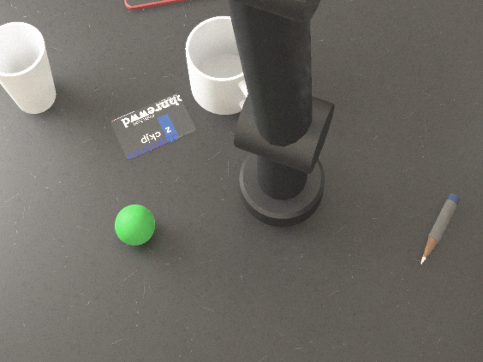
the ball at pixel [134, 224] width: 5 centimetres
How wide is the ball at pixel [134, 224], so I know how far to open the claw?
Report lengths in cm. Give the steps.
True span = 5.0 cm (as stated)
So the width is 5.0 cm.
